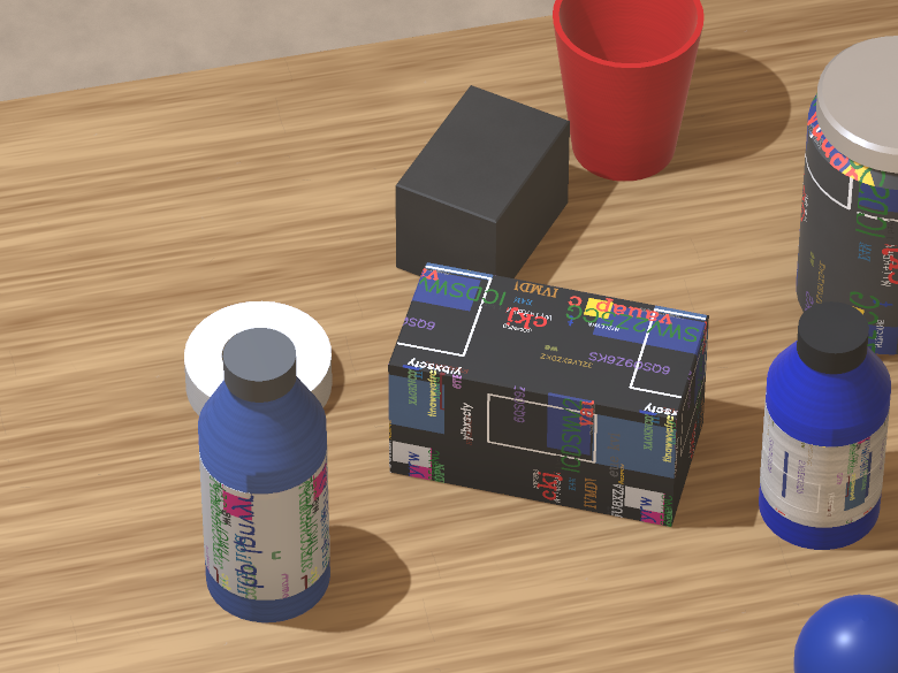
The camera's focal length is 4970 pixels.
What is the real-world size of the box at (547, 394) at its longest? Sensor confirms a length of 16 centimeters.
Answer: 16 centimeters
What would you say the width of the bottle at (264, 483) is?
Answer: 6 centimeters
